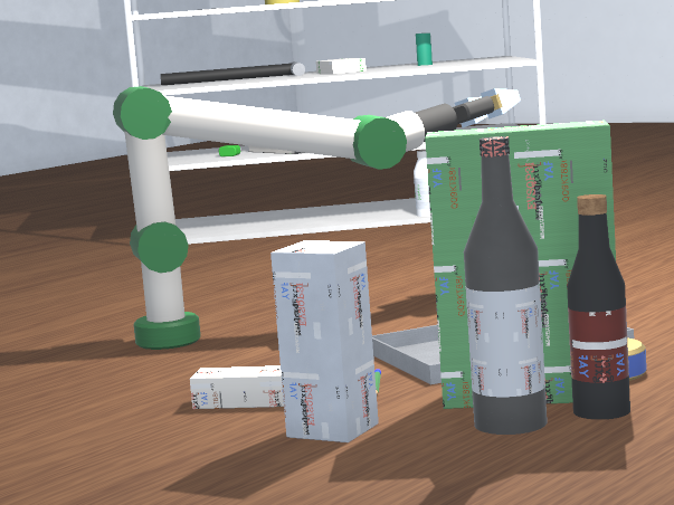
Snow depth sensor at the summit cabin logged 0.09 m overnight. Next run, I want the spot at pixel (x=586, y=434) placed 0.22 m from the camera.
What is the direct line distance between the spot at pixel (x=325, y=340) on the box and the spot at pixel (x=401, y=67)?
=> ~1.6 m
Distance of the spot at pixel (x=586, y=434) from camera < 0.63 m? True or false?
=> False
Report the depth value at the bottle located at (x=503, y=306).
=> ~1.45 m
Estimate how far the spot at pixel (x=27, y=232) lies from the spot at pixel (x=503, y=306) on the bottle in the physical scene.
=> ~1.96 m
